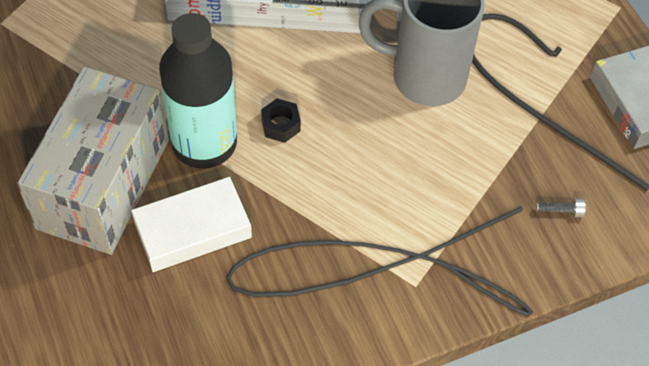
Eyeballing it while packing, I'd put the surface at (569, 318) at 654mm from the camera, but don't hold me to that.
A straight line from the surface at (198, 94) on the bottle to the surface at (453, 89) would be 244mm long.
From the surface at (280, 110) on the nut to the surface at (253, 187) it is 77mm.
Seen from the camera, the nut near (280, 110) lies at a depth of 984mm.
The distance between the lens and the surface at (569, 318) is 1869mm.
